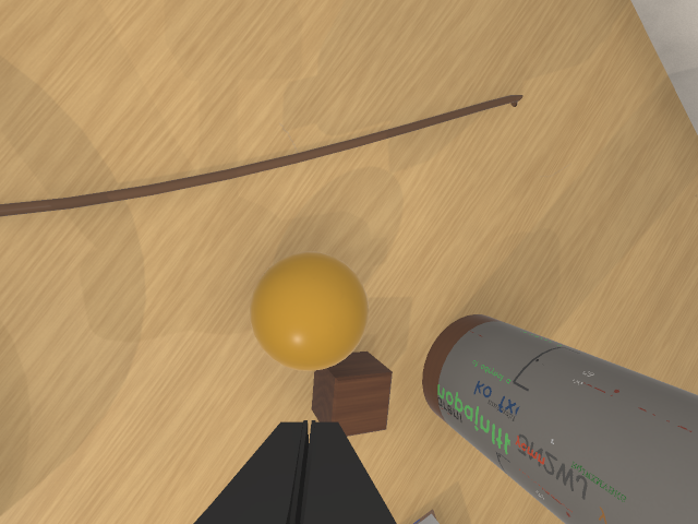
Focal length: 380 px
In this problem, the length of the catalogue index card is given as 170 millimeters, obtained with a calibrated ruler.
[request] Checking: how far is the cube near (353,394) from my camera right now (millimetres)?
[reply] 169 millimeters
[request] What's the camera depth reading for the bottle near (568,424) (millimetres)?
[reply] 142 millimeters
